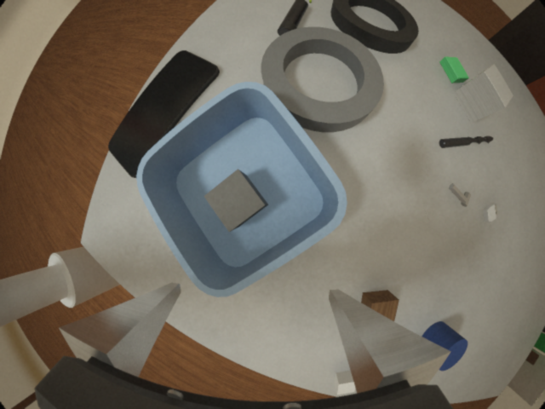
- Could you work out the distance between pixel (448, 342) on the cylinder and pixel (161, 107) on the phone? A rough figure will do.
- 40 centimeters
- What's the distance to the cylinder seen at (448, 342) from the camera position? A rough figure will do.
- 13 centimeters
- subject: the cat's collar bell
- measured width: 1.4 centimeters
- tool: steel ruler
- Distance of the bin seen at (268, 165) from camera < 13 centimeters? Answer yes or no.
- no
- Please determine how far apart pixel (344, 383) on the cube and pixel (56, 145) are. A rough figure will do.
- 220 centimeters
